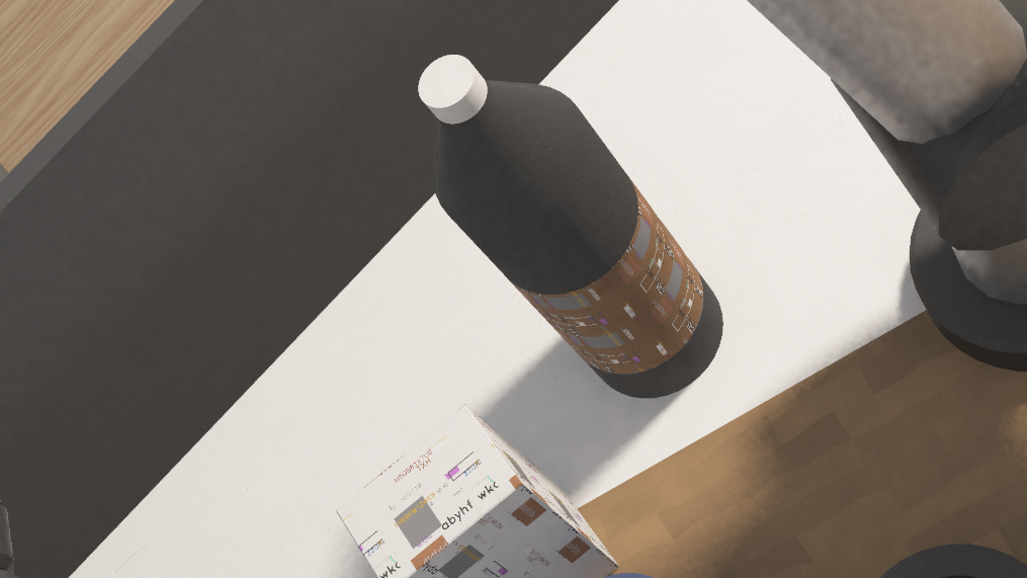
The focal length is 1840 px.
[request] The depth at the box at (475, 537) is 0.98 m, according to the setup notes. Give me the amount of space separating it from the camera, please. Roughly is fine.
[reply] 0.98 m.
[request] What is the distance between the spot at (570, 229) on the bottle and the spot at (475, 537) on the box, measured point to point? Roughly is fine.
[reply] 0.17 m.
